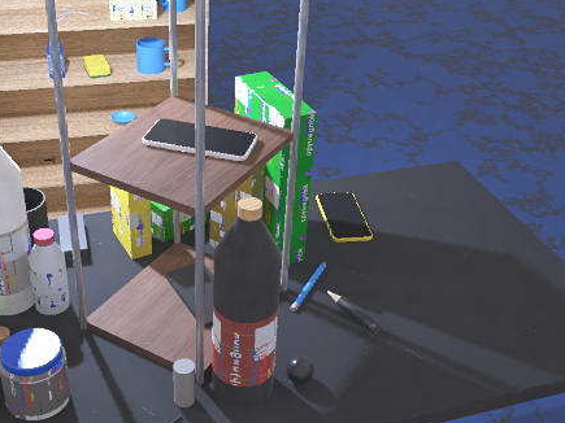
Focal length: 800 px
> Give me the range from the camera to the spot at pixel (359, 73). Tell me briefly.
3.682 metres, roughly.
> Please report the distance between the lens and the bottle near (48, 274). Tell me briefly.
Its depth is about 1.211 metres.
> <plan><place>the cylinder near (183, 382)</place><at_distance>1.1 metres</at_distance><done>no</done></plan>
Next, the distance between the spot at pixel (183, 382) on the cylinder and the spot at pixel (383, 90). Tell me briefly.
It's about 2.637 metres.
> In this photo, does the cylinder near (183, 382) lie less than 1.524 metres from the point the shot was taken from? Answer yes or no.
yes
